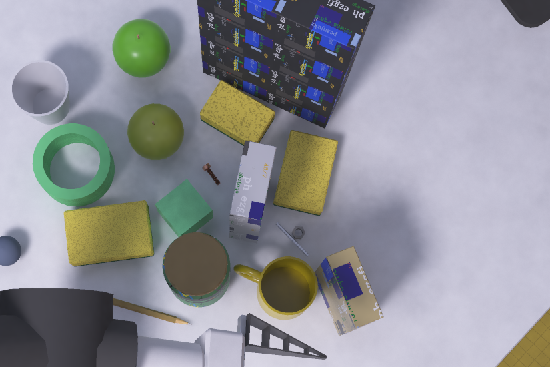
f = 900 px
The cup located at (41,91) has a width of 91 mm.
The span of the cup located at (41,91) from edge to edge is 91 mm.
